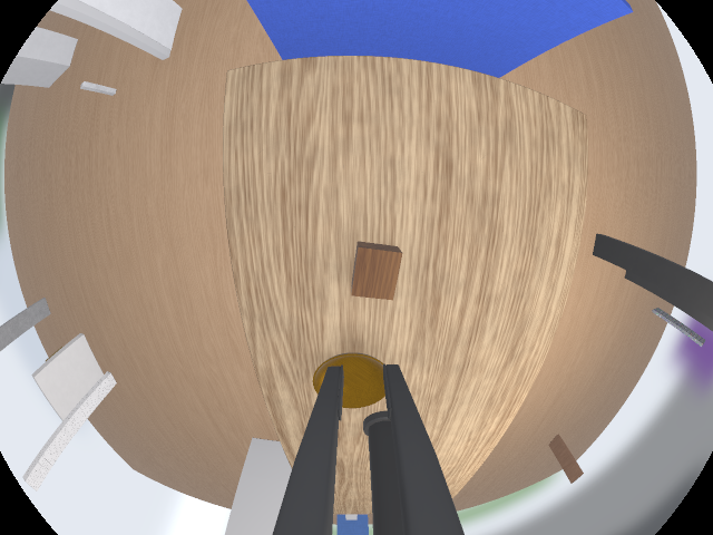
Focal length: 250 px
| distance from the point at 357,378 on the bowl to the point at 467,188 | 369 millimeters. |
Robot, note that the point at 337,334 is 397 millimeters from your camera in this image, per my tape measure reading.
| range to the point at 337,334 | 397 millimeters. |
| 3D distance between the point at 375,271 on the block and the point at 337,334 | 139 millimeters. |
